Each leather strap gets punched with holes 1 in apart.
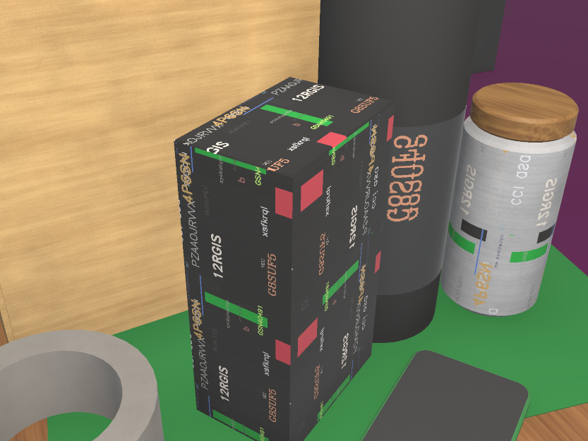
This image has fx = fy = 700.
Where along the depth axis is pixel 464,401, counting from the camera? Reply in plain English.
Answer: I'd estimate 16.1 in.
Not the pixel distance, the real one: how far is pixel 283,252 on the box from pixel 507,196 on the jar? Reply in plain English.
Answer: Around 7.2 in, point to point.
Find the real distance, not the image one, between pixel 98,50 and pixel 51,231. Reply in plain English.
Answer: Approximately 4.3 in.
